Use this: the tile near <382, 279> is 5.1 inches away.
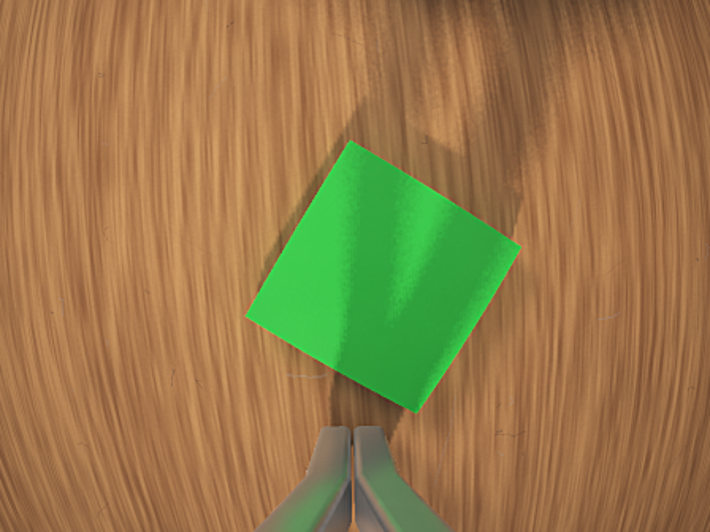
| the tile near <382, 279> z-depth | 5.1 inches. |
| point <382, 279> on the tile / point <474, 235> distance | 1.2 inches. |
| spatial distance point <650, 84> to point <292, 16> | 5.5 inches. |
